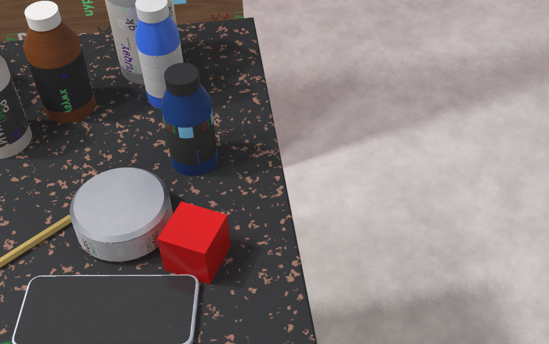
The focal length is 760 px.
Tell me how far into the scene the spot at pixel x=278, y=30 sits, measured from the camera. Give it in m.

1.957 metres

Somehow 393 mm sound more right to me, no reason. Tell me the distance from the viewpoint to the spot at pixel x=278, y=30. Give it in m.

1.957 metres

